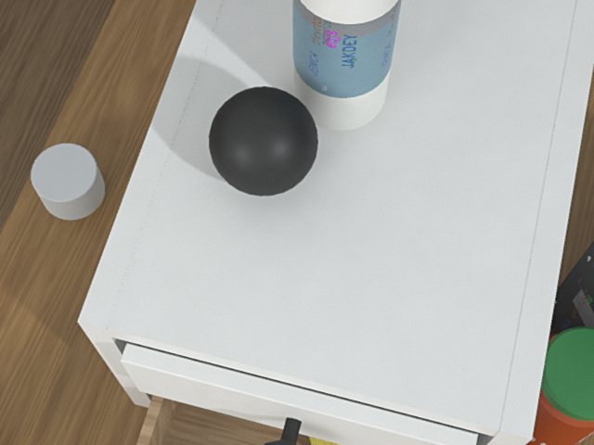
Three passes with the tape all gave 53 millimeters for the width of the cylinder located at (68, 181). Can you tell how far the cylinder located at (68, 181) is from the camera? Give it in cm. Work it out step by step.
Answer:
True span = 5.3 cm (given)
Edge pixels: (39, 196), (97, 167)
Span in pixels = sqrt((97 - 39)**2 + (196 - 167)**2) = 65 px
Focal length ~ 960 px
Distance from the camera = focal length * true span / span in pixels = 960 * 5.3 / 65 = 78.3 cm
